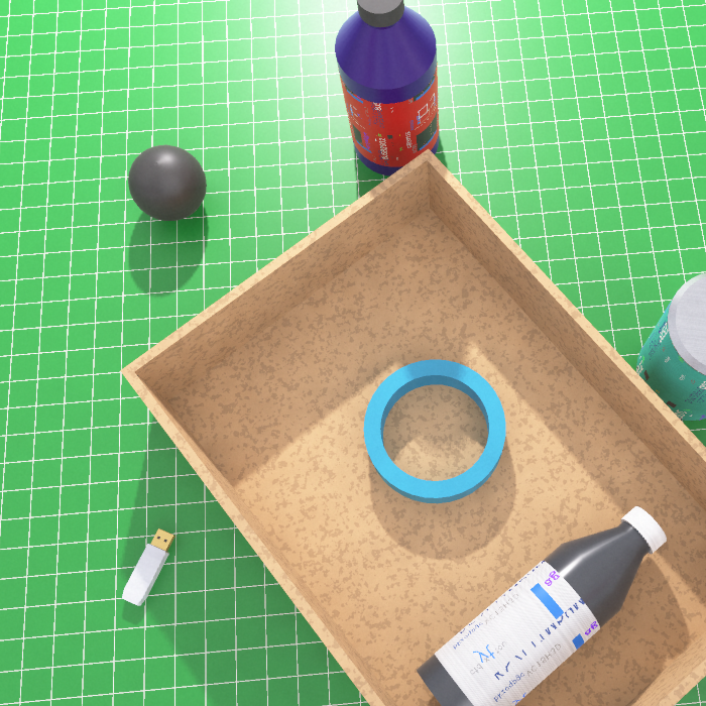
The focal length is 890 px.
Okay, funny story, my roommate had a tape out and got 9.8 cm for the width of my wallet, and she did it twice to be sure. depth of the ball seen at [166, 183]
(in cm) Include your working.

Actual size ≈ 5.5 cm
Endpoints: (128, 183), (206, 183)
Size in pixels = 206 − 128 = 78 px
Distance = focal length × actual size ÷ size in pixels = 890 × 5.5 ÷ 78 = 62.8 cm
